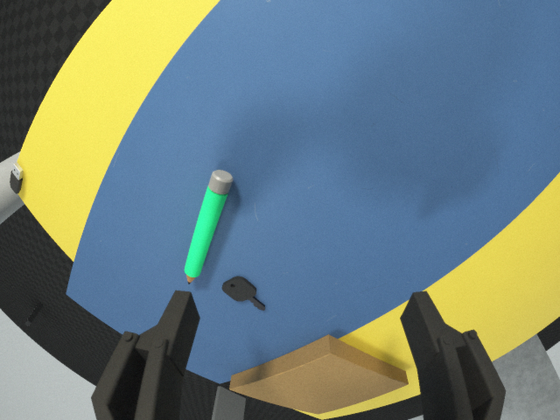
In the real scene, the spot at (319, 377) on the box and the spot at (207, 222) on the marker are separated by 0.214m, point to point.
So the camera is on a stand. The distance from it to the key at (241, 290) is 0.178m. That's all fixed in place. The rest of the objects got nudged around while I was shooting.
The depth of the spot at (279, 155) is 0.129m.
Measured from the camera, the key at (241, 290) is 0.178m away.
